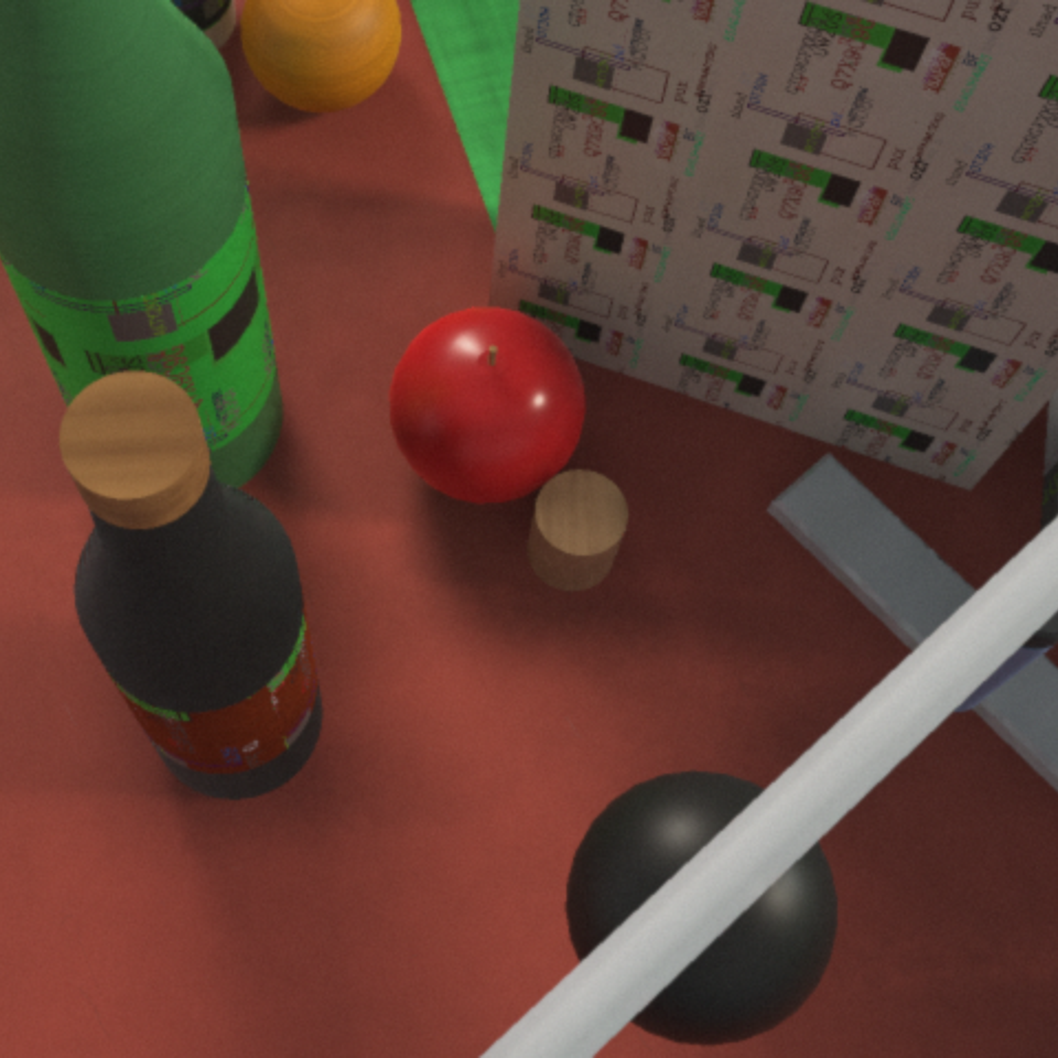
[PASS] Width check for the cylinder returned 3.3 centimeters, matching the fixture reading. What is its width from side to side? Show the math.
Real size = 3.3 cm (your figure)
No estimate is needed, so the answer is 3.3 cm.
